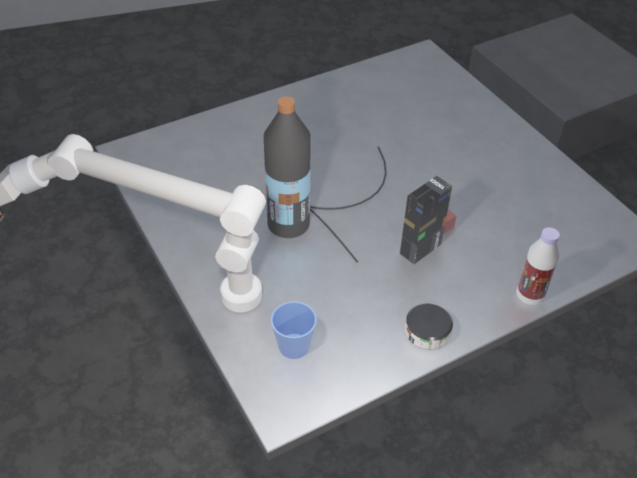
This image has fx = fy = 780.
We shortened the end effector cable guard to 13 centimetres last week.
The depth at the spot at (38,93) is 302 centimetres.
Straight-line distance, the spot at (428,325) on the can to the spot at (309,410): 26 centimetres.
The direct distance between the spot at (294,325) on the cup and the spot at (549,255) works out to 47 centimetres.
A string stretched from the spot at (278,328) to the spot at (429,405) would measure 85 centimetres.
